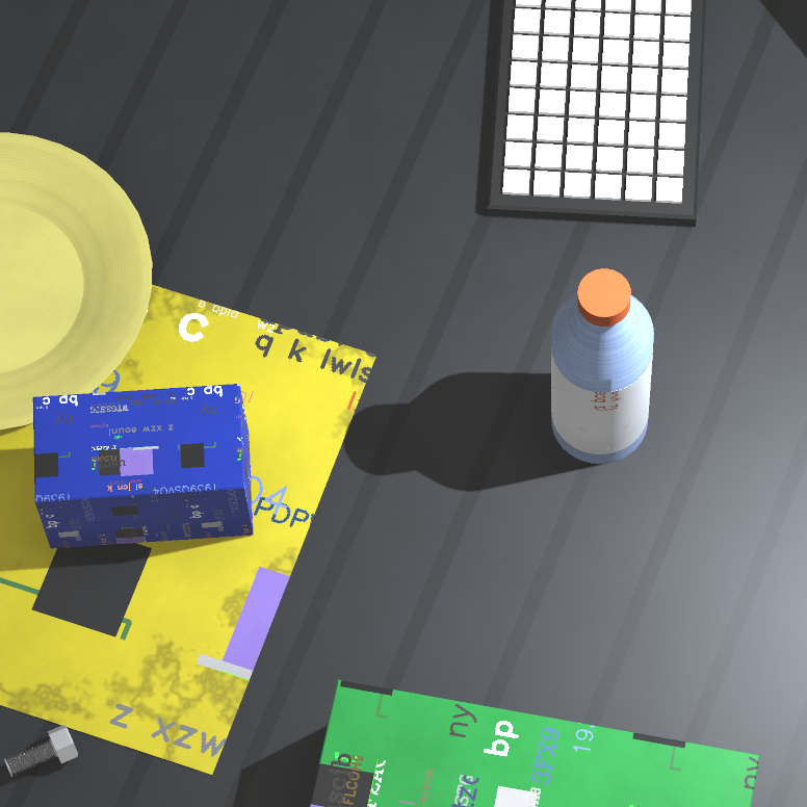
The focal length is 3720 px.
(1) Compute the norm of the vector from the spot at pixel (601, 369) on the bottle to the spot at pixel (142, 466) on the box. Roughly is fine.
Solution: 27cm
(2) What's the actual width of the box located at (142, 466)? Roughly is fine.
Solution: 13cm
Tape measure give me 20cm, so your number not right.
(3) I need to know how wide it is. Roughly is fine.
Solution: 20cm
